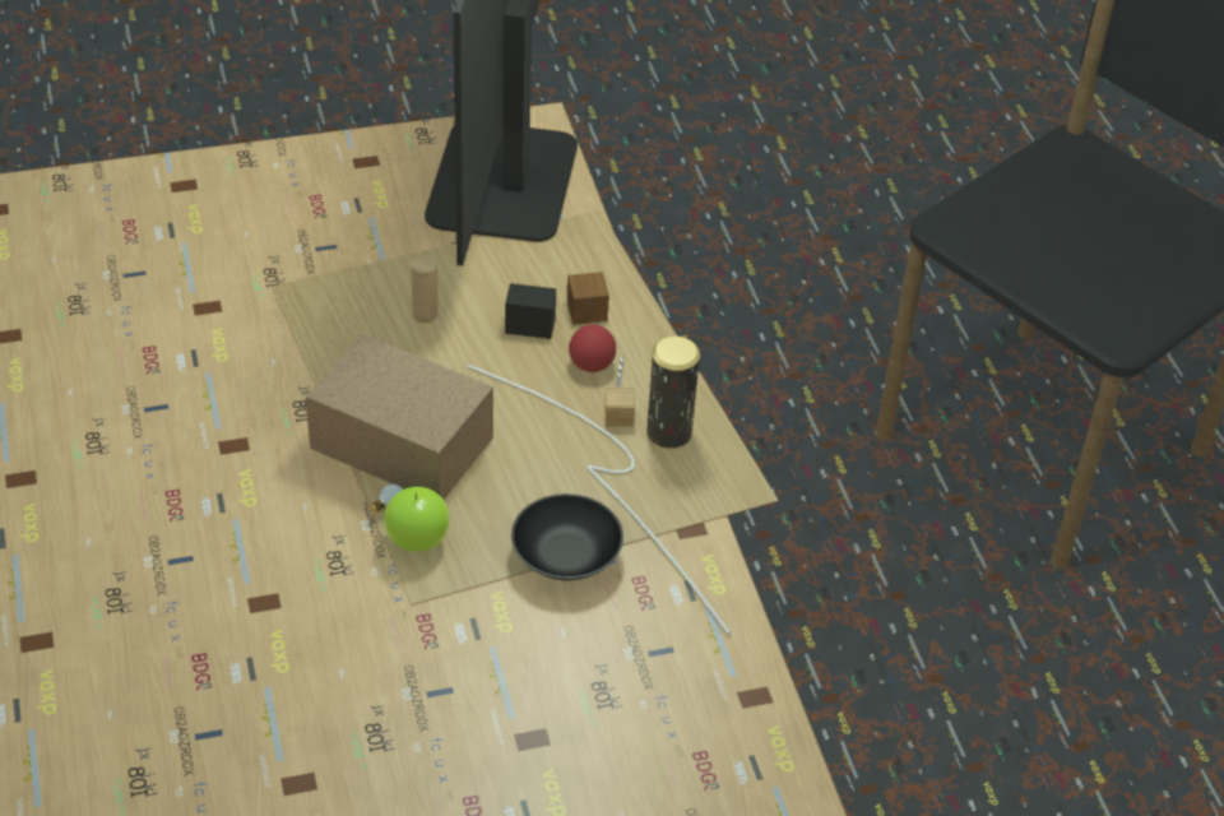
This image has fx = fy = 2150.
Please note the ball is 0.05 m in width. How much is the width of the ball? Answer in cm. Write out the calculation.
True size = 5.0 cm, as given
Answer: 5.0 cm
